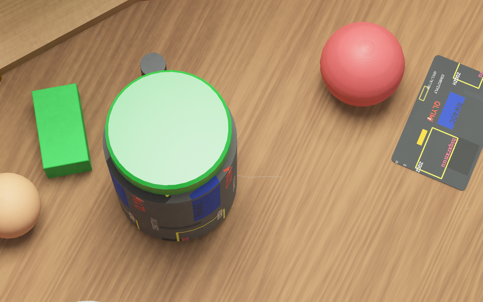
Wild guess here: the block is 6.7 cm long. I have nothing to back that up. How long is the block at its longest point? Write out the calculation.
Depth ~ 81.5 cm
Edges: (54, 87), (68, 174)
Size in the image = sqrt((68 - 54)**2 + (174 - 87)**2) = 88 px
Focal length ~ 1220 px
Real size = depth * size in the image / focal length = 81.5 * 88 / 1220 = 5.9 cm
